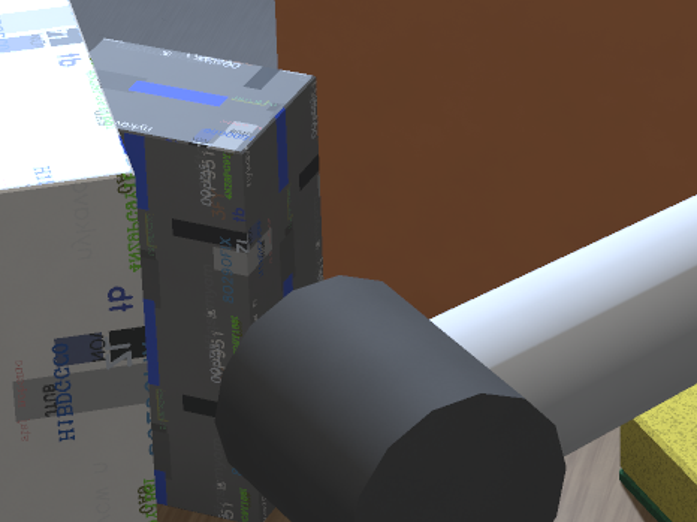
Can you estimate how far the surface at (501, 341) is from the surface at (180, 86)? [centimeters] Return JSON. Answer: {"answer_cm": 48}
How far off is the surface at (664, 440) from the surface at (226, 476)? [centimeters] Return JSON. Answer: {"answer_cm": 17}
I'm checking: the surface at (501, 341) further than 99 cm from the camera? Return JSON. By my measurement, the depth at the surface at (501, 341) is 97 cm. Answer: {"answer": false}
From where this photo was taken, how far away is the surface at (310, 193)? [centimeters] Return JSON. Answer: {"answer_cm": 143}
